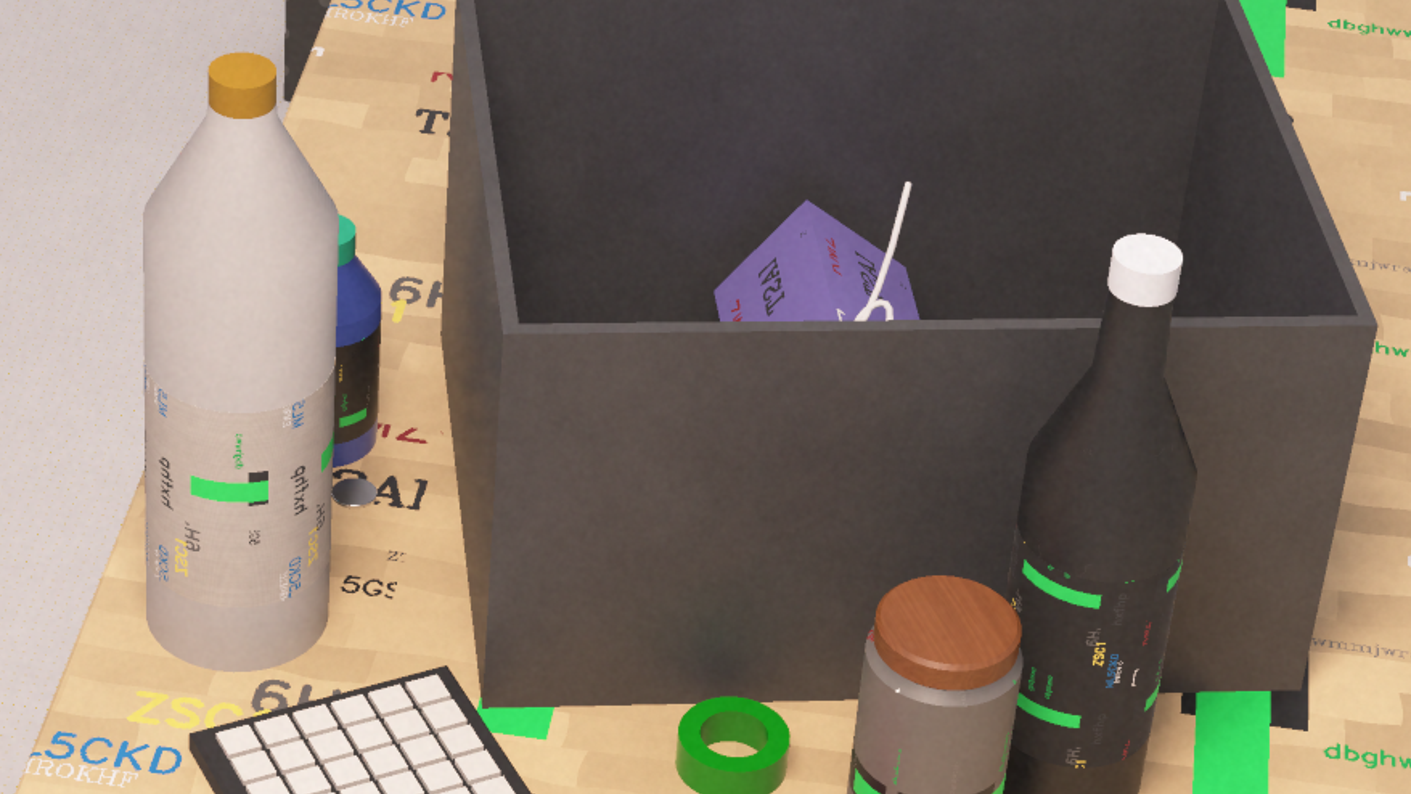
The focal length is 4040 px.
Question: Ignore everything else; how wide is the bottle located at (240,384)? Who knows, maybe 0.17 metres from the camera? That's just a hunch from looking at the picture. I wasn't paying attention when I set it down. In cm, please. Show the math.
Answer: Distance ≈ 184.4 cm
Endpoints: (145, 361), (335, 361)
Size in the image = 335 - 145 = 190 px
True size = distance · size in the image / focal length = 184.4 · 190 / 4040 = 8.7 cm
